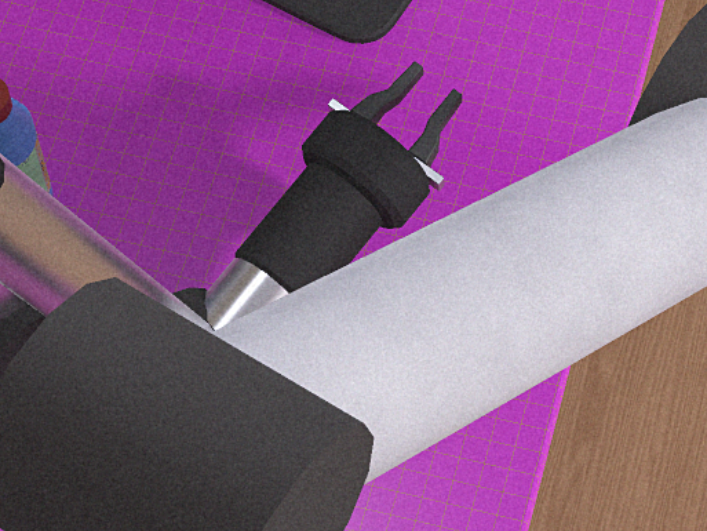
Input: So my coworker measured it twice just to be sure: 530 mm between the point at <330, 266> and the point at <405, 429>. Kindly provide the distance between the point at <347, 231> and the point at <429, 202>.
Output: 123 mm
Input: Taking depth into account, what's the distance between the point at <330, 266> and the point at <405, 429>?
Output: 530 mm
